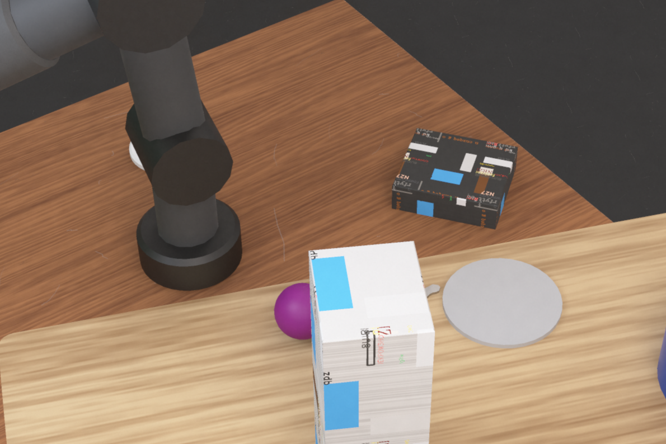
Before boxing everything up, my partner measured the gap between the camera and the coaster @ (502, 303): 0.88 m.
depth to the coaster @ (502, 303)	0.88 m
